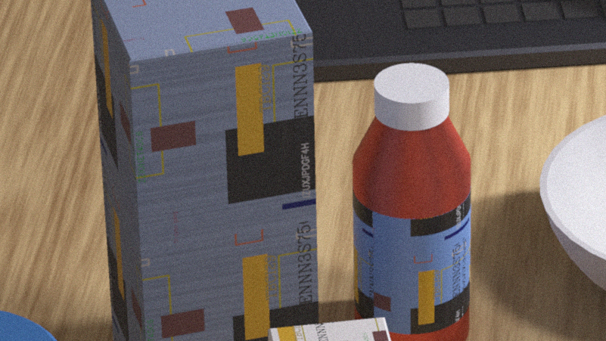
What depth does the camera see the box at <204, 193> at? Around 47 inches.
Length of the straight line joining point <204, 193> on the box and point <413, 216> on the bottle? Around 4.7 inches.
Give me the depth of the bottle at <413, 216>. Around 50.4 inches.
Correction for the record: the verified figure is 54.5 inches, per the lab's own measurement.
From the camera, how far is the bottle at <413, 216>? 54.5 inches.
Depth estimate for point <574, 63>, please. Around 64.2 inches.
